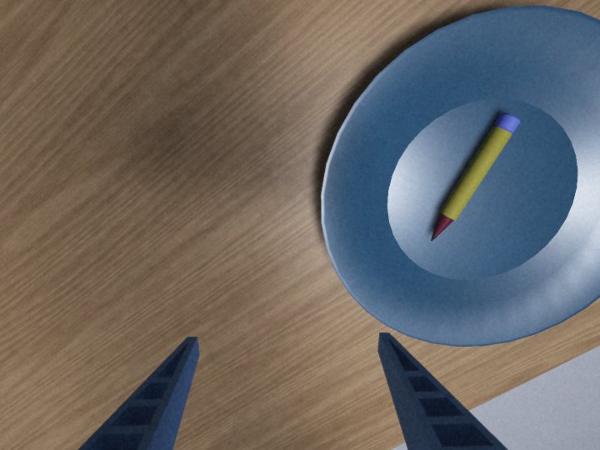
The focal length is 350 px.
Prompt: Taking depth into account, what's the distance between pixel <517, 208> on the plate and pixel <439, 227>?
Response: roughly 6.6 cm

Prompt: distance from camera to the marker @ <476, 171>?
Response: About 25.6 cm from the camera.

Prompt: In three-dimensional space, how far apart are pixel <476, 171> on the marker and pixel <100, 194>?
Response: About 28.9 cm apart.

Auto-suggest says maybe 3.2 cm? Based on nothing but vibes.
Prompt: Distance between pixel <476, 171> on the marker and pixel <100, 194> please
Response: I get 28.9 cm.

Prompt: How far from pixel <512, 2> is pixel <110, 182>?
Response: Straight line: 31.6 cm.

